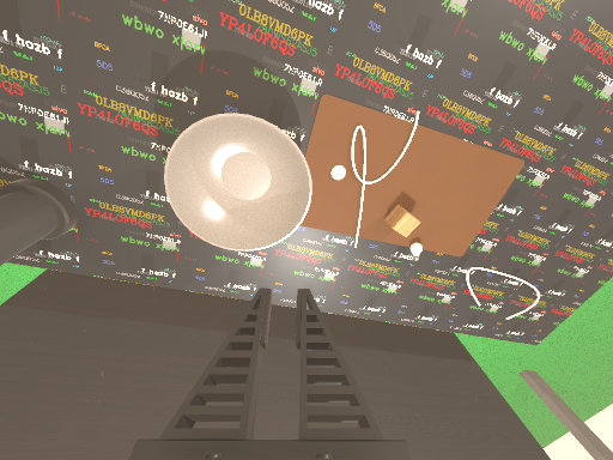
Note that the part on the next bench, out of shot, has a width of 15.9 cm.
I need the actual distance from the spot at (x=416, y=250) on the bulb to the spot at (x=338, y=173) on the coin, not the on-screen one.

21.8 cm

